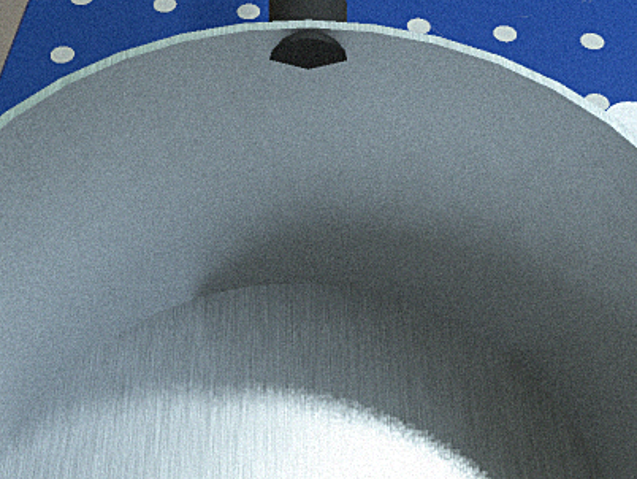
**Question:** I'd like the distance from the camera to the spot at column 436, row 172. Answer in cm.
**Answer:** I'd say 35.9 cm.

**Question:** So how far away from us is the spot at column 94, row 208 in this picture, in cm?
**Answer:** Looks like 34.8 cm.

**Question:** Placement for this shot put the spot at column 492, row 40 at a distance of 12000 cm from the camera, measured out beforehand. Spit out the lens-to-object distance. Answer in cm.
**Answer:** I think there's been a mix-up: it looks like 49.6 cm, not 12000 cm.

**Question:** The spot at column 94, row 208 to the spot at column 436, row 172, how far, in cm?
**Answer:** About 10 cm, straight-line.

